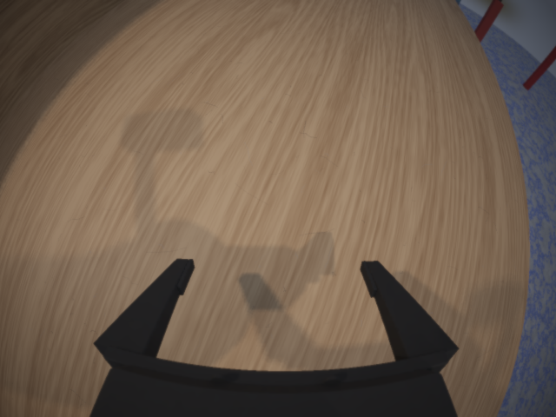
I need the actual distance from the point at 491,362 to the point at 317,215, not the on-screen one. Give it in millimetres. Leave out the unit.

222

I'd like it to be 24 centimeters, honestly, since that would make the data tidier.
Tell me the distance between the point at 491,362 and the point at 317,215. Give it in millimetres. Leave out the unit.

222

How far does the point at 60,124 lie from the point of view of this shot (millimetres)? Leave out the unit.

205

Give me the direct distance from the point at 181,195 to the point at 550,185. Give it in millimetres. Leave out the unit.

2198

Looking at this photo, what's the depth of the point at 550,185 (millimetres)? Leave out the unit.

1018

